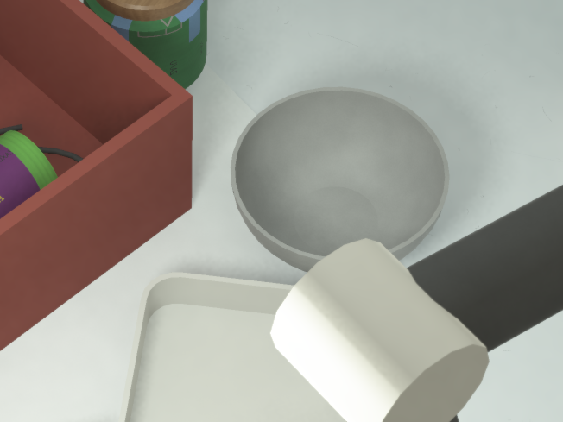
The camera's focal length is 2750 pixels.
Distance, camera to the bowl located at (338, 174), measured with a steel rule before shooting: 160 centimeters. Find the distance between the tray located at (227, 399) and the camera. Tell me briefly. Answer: Seen from the camera, the tray located at (227, 399) lies at a depth of 151 centimeters.
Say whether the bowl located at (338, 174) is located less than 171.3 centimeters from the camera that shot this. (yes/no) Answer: Yes
